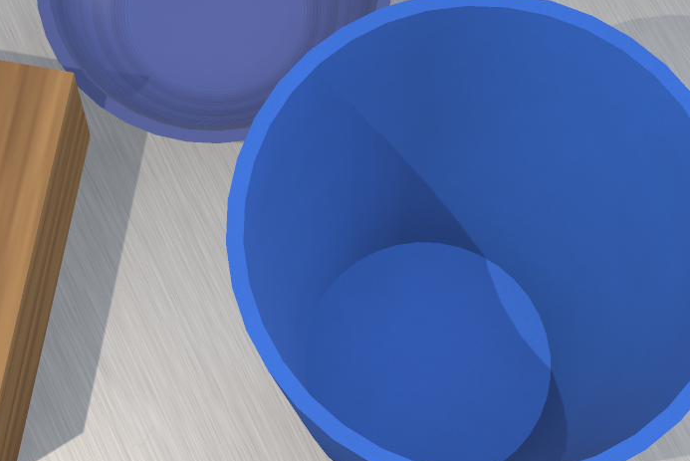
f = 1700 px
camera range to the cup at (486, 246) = 398 mm
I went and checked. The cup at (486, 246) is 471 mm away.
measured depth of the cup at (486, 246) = 471 mm
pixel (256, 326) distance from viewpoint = 340 mm
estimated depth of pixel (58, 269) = 472 mm
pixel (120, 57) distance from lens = 486 mm
